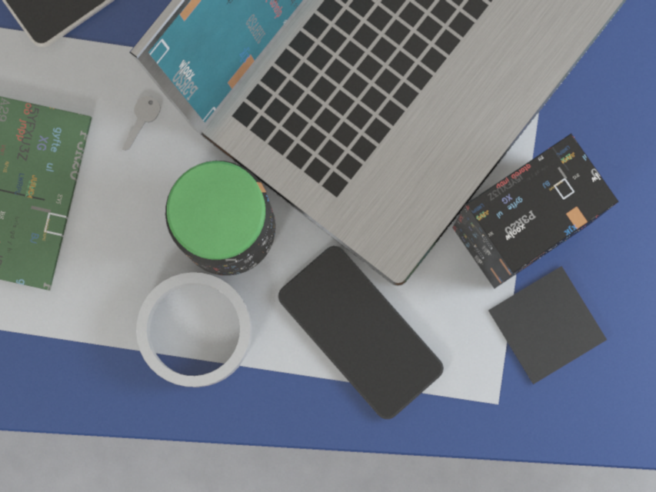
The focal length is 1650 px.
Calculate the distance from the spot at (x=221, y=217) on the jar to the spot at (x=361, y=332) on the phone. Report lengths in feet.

Somewhere around 0.6 feet.

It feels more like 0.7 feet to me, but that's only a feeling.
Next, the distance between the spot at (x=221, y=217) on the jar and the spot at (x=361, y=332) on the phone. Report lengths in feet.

Looks like 0.6 feet.

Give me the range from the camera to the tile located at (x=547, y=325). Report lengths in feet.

4.5 feet or so.

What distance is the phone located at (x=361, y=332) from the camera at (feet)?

It's roughly 4.5 feet from the lens.

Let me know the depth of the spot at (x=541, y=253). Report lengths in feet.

The camera is 4 feet from the spot at (x=541, y=253).

